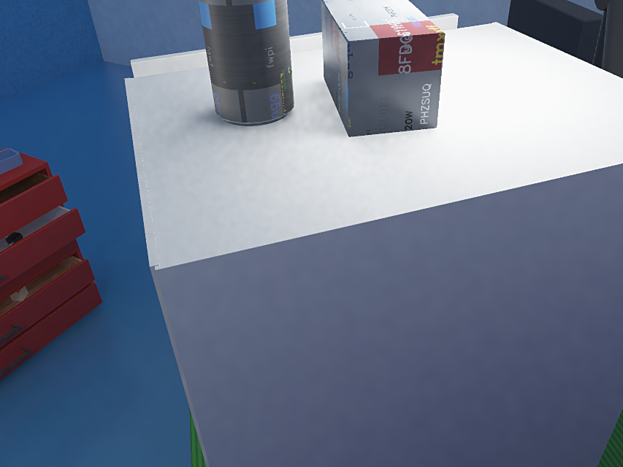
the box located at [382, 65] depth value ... 39.5 centimeters
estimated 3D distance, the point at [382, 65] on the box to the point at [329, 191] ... 10.4 centimeters
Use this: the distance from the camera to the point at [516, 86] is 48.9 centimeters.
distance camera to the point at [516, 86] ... 48.9 centimeters
